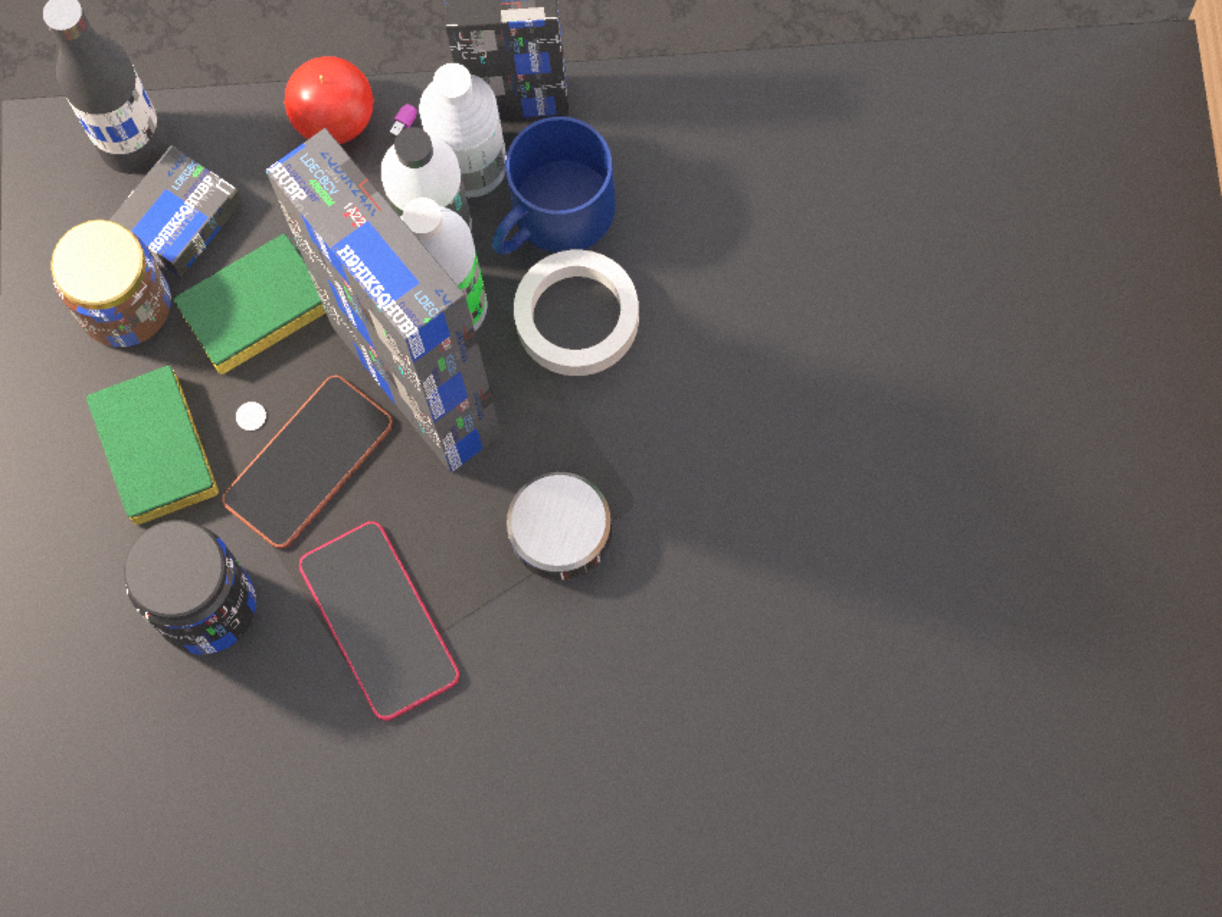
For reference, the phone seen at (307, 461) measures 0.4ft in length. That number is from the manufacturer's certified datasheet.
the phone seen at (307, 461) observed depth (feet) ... 5.2
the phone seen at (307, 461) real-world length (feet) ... 0.4
